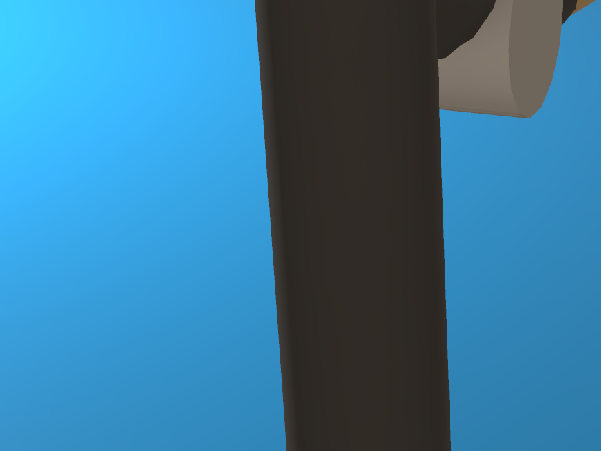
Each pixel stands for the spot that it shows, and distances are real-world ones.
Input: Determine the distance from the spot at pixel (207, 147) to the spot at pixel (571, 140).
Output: The spot at pixel (207, 147) and the spot at pixel (571, 140) are 10.1 inches apart.
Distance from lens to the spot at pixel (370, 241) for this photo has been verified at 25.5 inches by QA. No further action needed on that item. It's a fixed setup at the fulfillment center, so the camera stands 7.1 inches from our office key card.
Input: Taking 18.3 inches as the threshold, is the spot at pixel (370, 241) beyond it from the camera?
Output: yes
